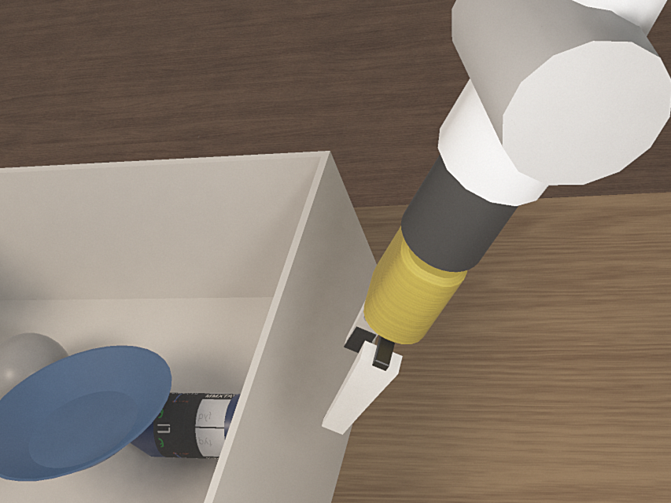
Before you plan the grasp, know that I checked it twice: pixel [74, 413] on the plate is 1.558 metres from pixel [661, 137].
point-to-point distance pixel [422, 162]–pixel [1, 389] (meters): 1.503
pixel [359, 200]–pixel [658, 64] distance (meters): 1.964
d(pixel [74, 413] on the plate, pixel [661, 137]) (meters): 1.558
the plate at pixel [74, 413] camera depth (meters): 1.141
